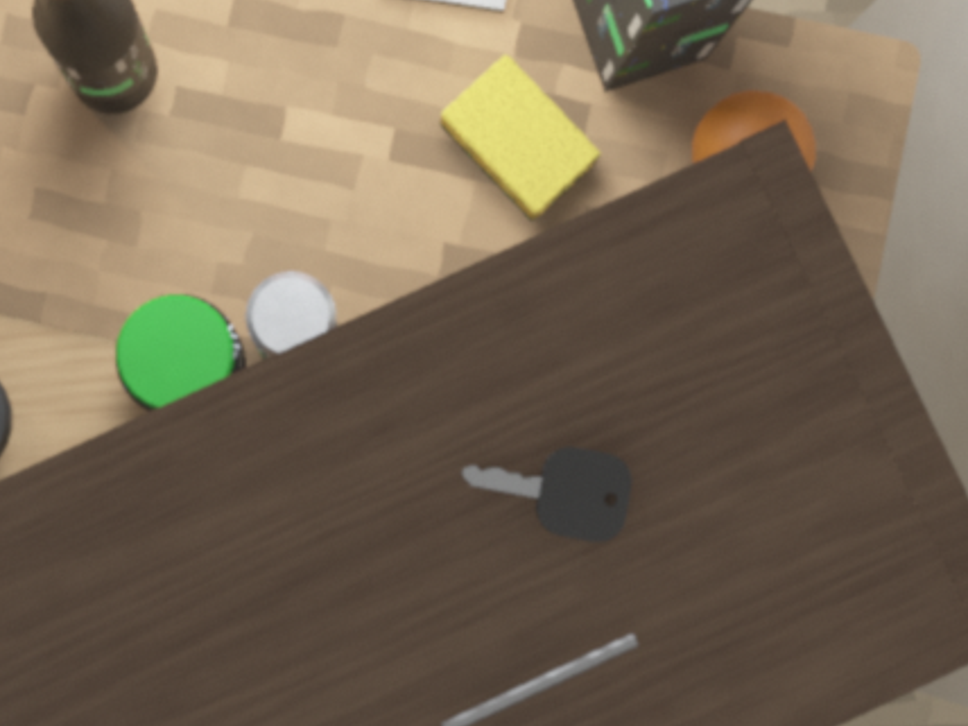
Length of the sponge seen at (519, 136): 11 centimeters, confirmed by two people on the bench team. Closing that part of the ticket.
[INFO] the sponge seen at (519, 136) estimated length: 11 centimeters
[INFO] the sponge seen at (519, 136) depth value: 142 centimeters
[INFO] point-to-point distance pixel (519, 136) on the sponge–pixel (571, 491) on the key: 82 centimeters
